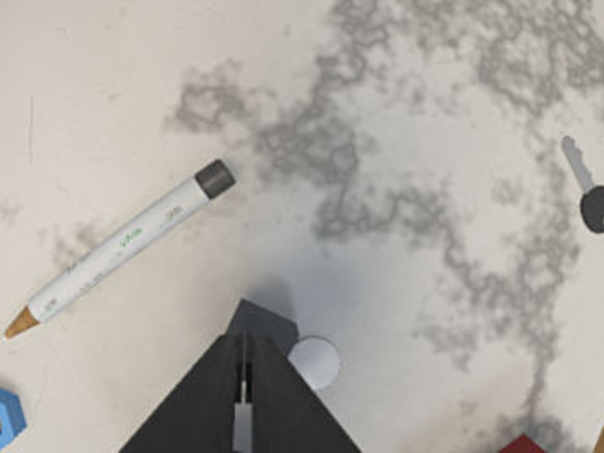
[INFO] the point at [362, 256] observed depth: 19.9 centimetres
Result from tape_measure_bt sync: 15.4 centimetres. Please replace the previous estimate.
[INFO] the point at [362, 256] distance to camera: 15.4 centimetres
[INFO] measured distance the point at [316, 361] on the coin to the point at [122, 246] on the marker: 6.8 centimetres
